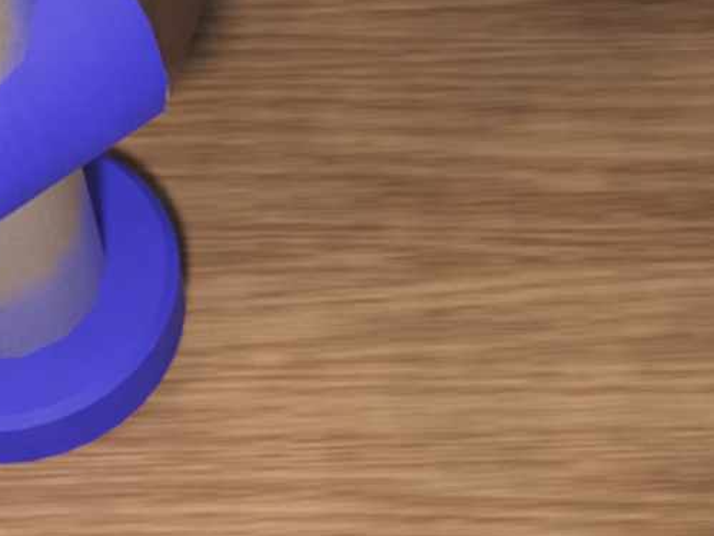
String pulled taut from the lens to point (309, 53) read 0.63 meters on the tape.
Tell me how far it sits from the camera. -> 0.63 meters
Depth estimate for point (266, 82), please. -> 0.623 meters
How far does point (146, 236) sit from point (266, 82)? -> 0.102 meters
